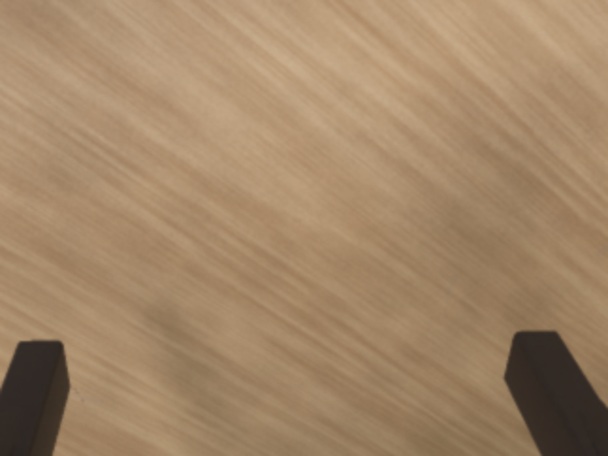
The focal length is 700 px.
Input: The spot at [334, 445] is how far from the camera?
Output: Somewhere near 21 cm.
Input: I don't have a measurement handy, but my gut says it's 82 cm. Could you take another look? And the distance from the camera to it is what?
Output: Roughly 21 cm from the viewpoint.
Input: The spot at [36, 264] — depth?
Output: The depth is 16.6 cm.
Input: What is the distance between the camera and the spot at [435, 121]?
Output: Close to 15.6 cm.
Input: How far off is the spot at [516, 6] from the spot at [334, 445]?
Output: My estimate is 13.2 cm.
